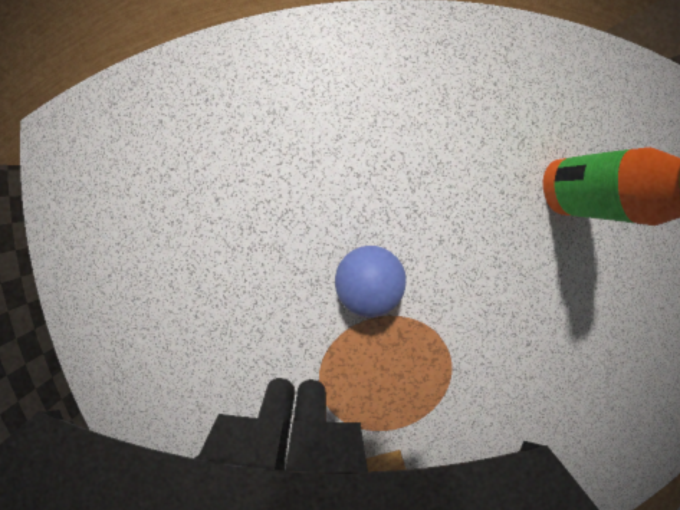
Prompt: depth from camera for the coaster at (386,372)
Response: Roughly 8.5 in.

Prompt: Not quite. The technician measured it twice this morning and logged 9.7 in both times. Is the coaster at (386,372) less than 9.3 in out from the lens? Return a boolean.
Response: False

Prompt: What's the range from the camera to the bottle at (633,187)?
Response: Roughly 5 in.

